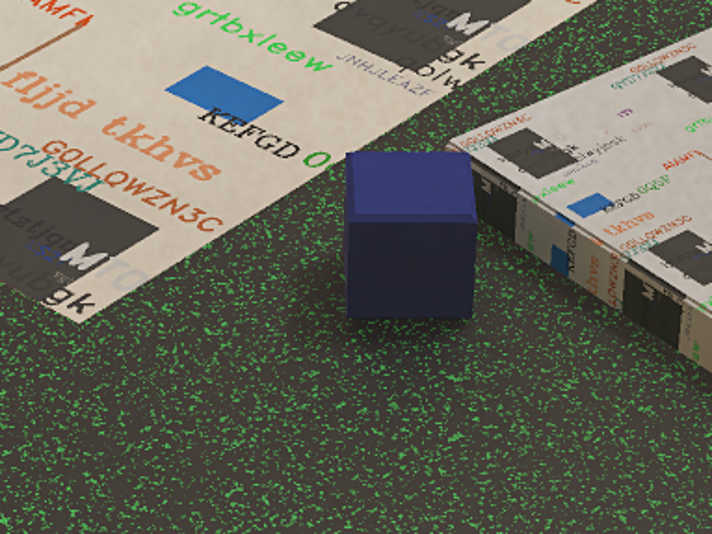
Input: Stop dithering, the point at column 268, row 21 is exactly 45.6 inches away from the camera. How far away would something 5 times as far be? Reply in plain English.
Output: That would be 228 inches.
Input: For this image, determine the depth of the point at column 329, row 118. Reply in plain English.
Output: That's 43.7 inches.
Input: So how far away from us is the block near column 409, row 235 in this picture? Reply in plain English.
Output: 39.4 inches.
